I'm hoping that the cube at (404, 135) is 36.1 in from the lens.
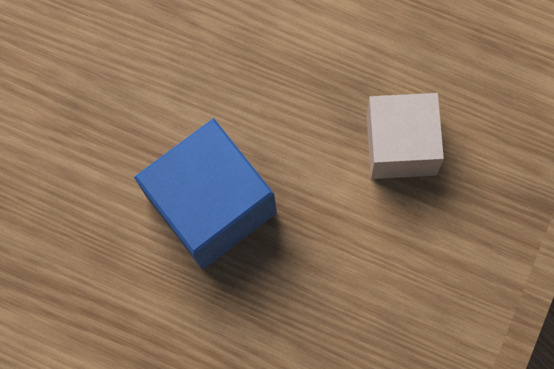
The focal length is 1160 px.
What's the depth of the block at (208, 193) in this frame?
19.2 in

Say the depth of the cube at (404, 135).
20 in

